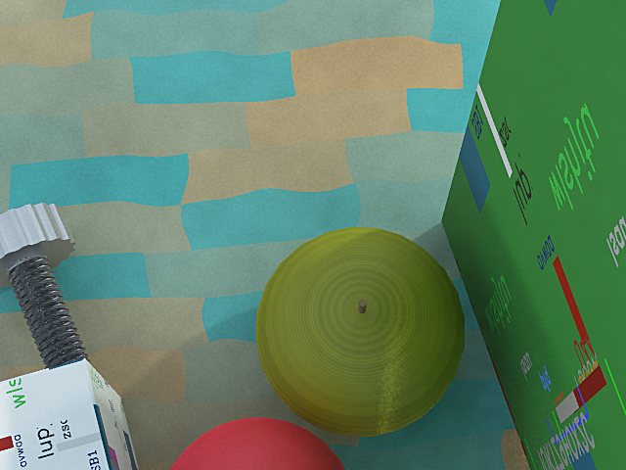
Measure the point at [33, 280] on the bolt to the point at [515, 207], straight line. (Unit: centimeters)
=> 18.8
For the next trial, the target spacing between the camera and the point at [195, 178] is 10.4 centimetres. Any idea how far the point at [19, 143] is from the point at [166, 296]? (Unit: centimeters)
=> 8.4
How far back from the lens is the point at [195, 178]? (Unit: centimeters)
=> 52.8
